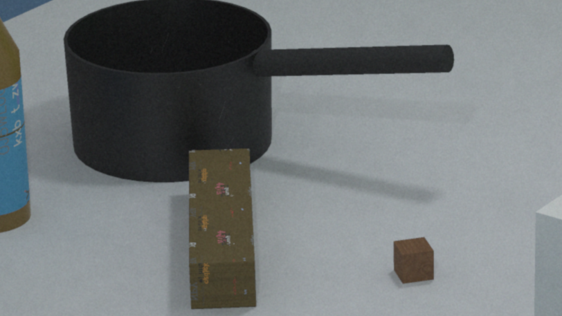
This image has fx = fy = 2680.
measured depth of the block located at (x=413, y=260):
2 m
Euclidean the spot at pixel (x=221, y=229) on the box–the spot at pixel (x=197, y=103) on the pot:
0.2 m
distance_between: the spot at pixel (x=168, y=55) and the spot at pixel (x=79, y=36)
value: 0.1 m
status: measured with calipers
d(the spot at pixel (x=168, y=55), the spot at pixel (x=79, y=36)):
0.1 m
